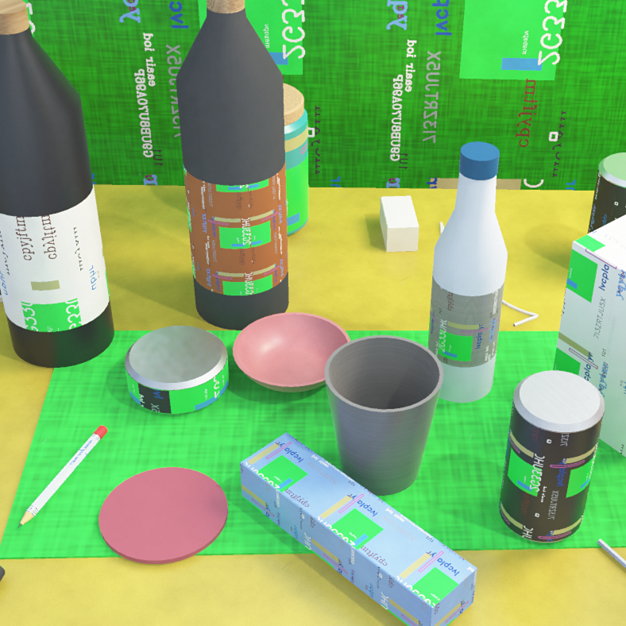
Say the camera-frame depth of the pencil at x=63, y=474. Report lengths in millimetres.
Roughly 874 mm

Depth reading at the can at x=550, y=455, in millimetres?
Roughly 800 mm

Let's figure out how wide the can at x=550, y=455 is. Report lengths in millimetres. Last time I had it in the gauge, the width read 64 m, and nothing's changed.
About 64 mm, going by the photo. Is 64 m a typo?

